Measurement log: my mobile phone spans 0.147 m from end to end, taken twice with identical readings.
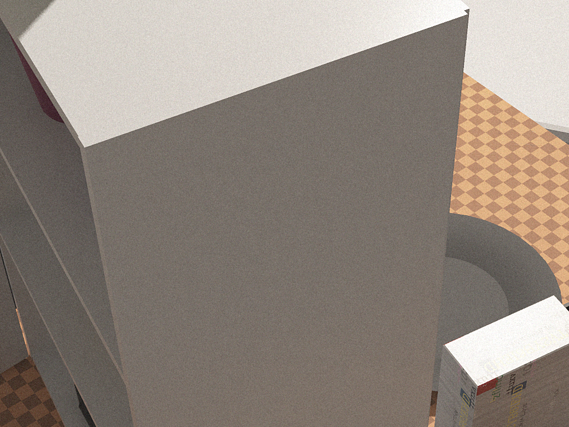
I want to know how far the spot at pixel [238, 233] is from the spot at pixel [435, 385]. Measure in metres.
0.443 m.
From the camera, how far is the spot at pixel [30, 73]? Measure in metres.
0.692 m.
